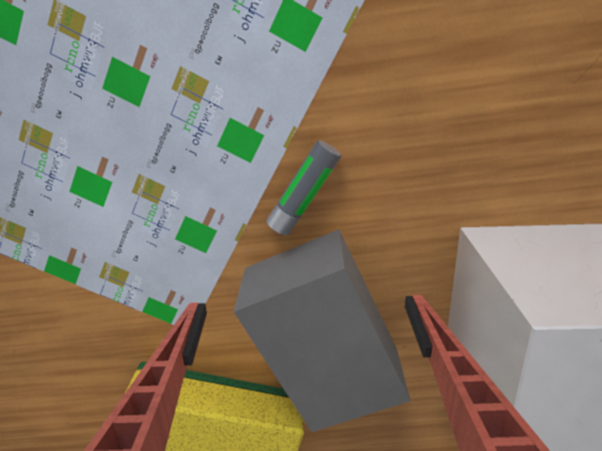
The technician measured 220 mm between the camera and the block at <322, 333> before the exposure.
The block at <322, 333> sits 220 mm from the camera.
